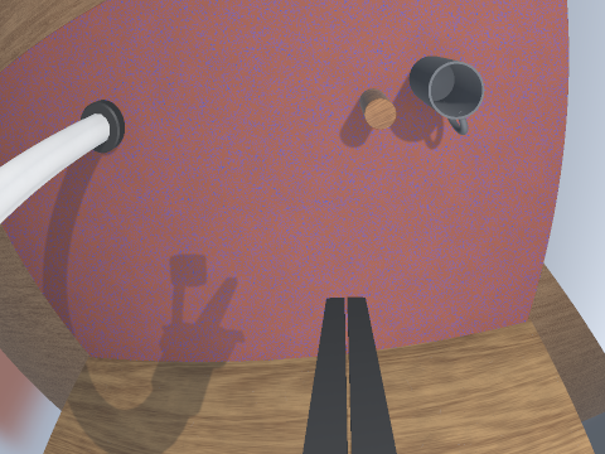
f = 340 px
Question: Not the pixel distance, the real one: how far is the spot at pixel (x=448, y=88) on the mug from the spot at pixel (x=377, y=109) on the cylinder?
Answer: 14.3 centimeters.

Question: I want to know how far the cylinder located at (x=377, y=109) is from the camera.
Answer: 37.8 centimeters.

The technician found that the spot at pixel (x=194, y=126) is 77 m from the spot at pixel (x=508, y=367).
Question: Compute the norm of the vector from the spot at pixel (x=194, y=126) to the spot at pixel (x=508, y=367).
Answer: 77 m can't be right. It looks like about 77.3 centimeters.

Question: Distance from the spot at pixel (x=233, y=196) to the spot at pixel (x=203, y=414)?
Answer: 50.9 centimeters.

